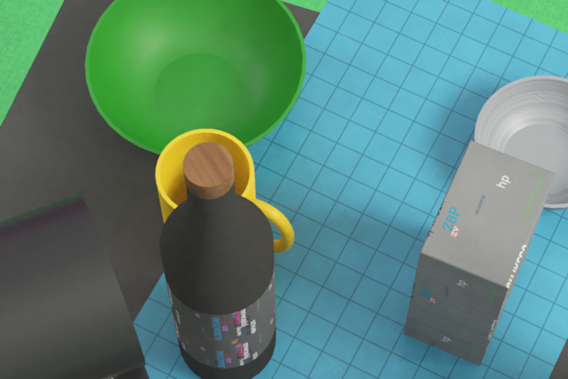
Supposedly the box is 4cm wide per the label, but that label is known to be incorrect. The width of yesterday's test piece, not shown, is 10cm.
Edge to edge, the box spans 7cm.
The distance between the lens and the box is 99cm.
